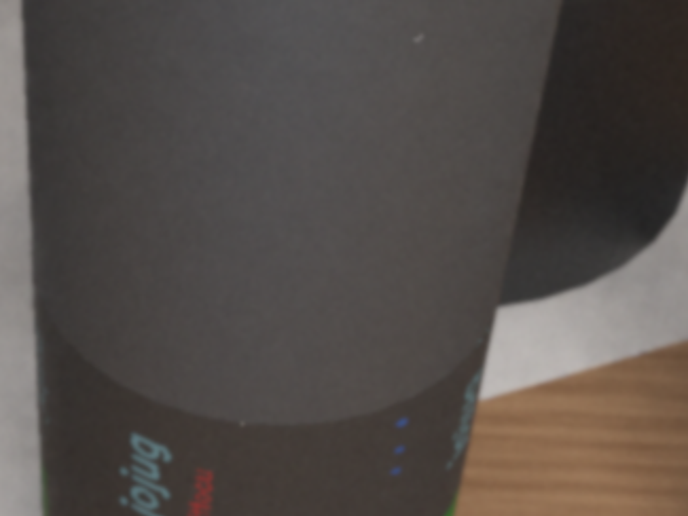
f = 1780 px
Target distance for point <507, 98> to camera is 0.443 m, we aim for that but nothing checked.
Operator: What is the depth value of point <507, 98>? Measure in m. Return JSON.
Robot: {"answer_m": 0.274}
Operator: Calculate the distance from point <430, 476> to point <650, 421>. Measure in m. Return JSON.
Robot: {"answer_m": 0.203}
